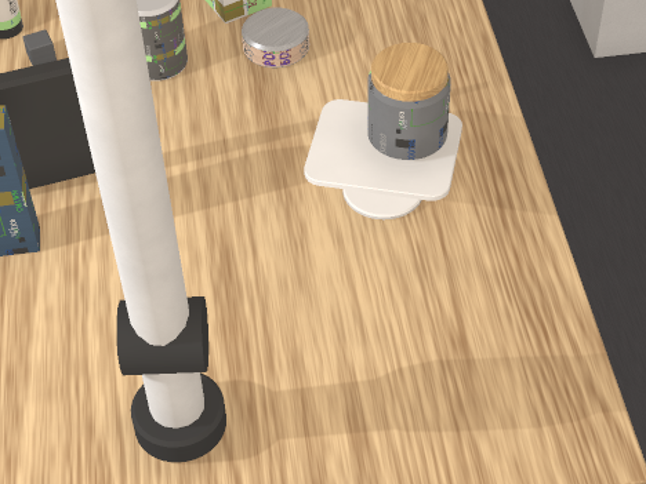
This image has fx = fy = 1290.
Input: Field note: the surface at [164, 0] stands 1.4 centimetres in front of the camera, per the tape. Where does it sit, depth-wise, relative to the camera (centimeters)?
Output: 1.4 centimetres can't be right. It looks like about 154 centimetres.
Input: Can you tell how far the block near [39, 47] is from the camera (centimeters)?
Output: 162 centimetres
